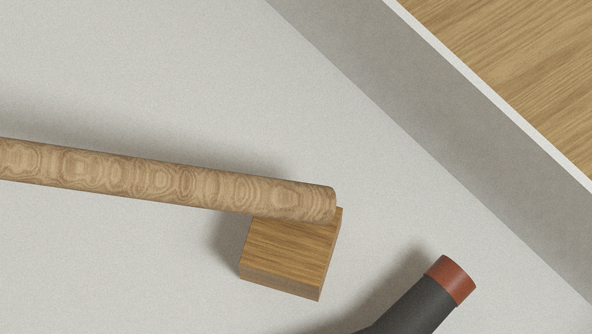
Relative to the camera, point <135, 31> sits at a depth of 1.6 meters.
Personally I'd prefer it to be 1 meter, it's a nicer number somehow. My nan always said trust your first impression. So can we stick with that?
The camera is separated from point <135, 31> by 1.6 meters.
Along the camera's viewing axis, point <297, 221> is 1.5 meters out.
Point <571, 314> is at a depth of 1.6 meters.
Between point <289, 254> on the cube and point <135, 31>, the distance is 0.2 meters.
